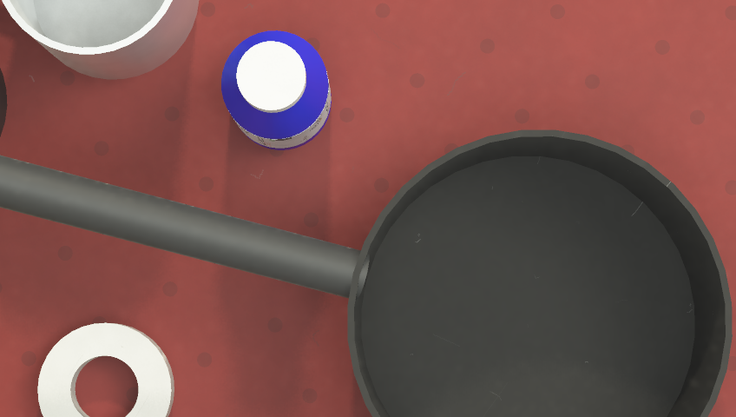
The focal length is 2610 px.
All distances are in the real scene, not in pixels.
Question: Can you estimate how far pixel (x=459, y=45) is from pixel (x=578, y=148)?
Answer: About 9.9 cm

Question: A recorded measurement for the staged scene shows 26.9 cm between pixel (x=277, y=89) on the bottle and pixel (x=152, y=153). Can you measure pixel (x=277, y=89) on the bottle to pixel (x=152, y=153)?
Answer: 26.9 cm

